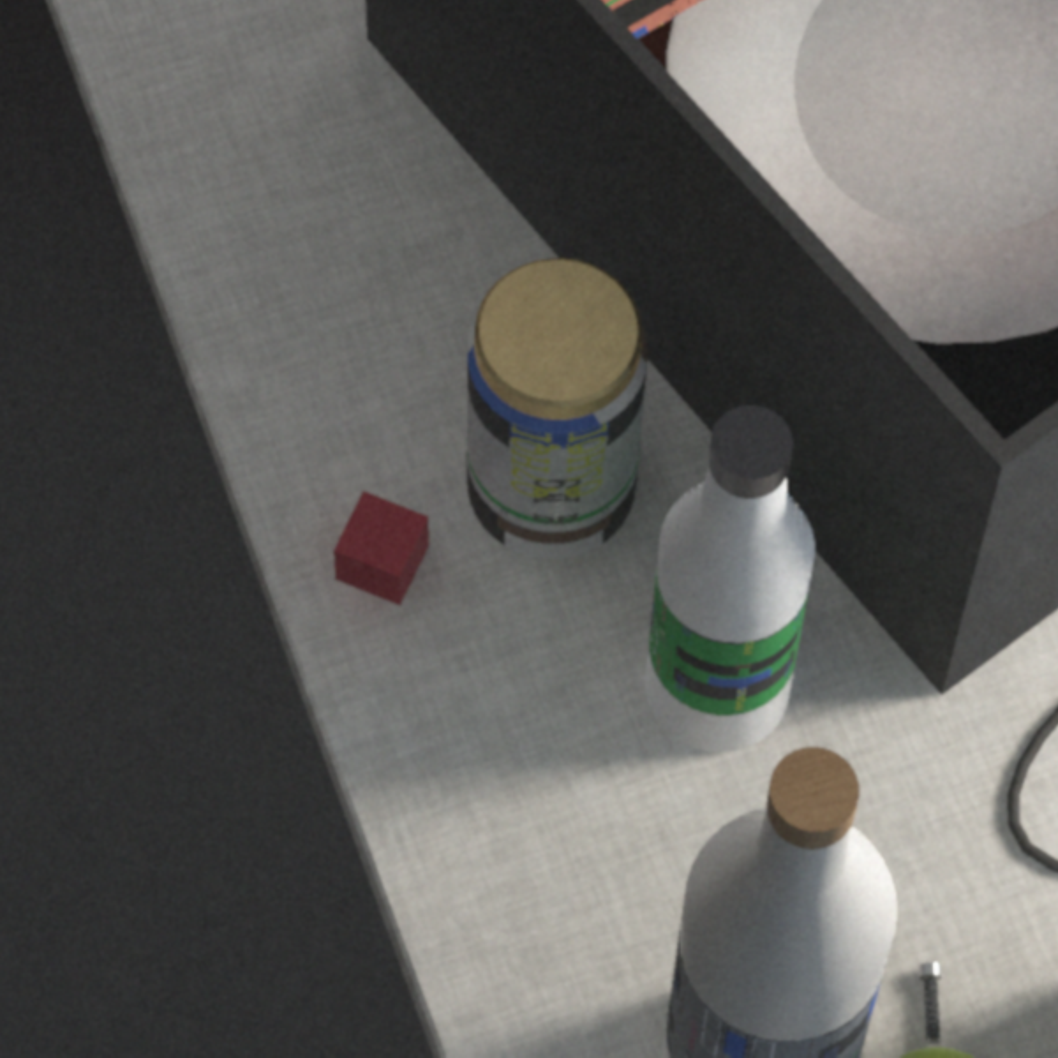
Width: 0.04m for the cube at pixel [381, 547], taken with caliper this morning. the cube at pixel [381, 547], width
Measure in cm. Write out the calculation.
Real size ≈ 4.0 cm, as given
So the width is 4.0 cm.
